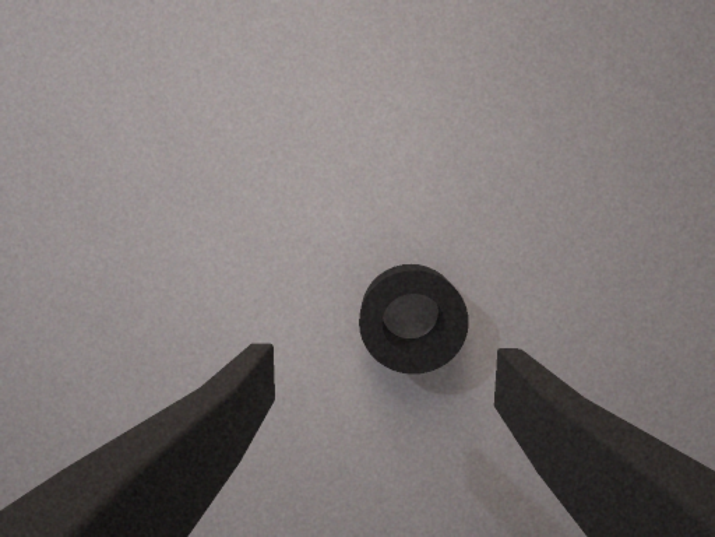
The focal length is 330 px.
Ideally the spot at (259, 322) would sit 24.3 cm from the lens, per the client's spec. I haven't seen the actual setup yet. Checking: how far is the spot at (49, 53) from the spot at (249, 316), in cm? 17.6
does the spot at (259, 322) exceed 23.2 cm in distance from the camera no
